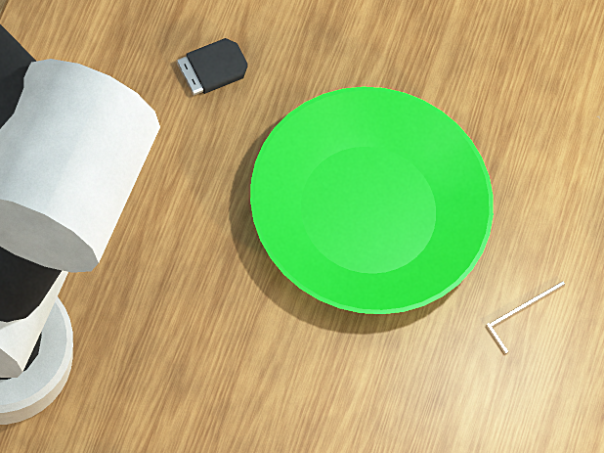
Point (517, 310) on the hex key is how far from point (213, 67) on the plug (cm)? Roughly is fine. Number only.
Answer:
27
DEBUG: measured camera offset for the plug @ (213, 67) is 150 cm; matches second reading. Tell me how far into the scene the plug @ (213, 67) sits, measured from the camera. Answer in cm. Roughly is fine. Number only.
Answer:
150
